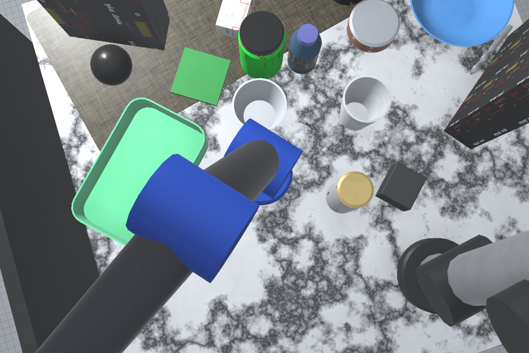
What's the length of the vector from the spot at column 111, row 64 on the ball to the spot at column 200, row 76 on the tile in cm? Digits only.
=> 14.7
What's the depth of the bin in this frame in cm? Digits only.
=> 89.8
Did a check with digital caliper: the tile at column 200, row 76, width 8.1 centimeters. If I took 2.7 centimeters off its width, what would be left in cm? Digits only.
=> 5.4
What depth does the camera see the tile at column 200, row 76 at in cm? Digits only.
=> 91
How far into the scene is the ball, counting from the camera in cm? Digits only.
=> 85.2
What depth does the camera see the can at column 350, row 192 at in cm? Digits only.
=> 76.3
